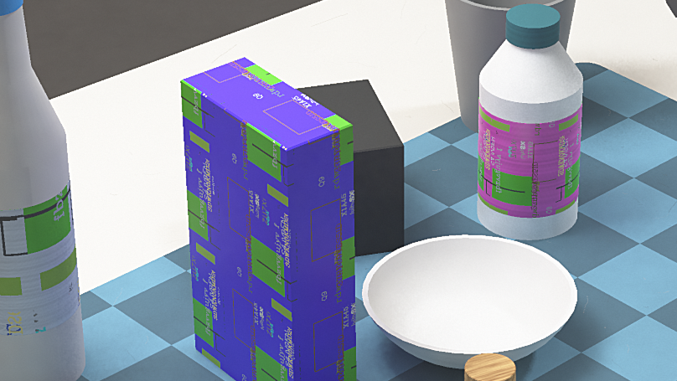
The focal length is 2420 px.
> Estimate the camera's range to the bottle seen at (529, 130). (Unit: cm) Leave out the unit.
134.5
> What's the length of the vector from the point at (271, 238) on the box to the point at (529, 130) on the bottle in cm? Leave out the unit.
21.8
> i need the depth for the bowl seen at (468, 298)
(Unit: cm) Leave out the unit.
132.4
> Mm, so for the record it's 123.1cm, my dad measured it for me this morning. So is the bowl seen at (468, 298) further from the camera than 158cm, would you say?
no
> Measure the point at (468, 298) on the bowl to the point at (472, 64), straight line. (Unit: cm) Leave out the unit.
17.7
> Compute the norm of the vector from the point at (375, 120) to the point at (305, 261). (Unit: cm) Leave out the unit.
18.1
